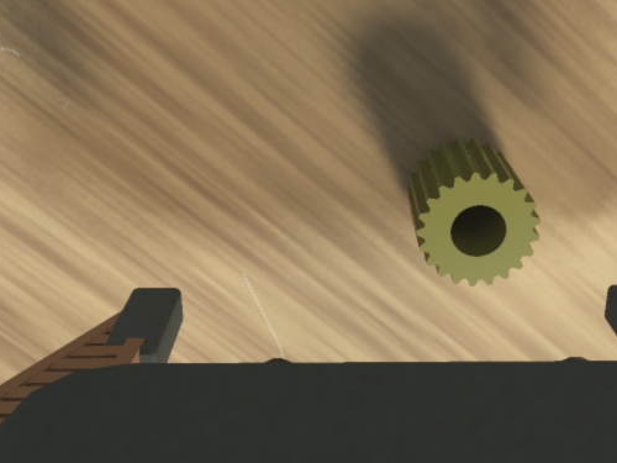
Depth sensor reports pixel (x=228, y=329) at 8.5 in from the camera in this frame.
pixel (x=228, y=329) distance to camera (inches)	8.5
